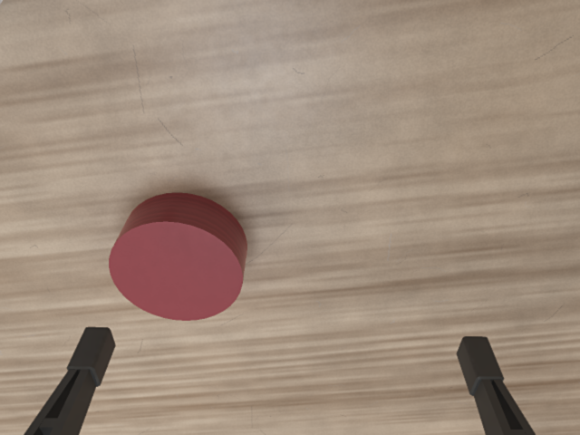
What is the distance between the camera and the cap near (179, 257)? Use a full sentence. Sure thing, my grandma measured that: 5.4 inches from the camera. Measured from the camera, the cap near (179, 257) is 5.4 inches away.
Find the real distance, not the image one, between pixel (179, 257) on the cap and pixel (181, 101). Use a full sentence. As the crow flies, pixel (179, 257) on the cap to pixel (181, 101) is 1.8 inches.
